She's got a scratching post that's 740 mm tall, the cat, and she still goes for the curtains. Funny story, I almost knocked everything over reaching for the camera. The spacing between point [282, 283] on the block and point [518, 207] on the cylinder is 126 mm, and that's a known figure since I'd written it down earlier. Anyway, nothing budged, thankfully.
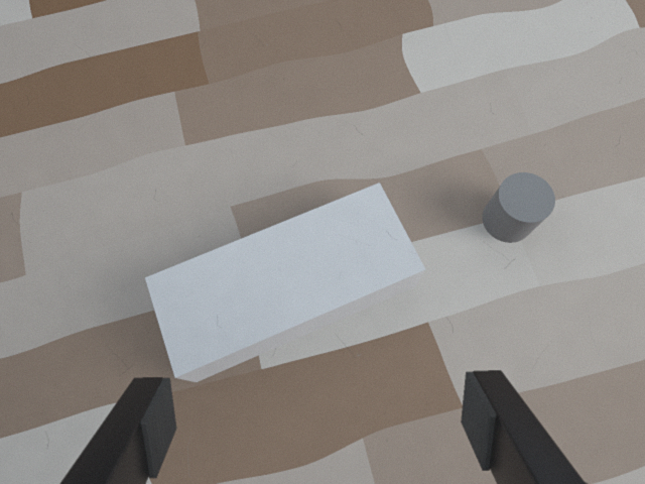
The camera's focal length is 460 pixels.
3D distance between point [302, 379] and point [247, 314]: 49 mm
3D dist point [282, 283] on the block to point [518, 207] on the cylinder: 126 mm
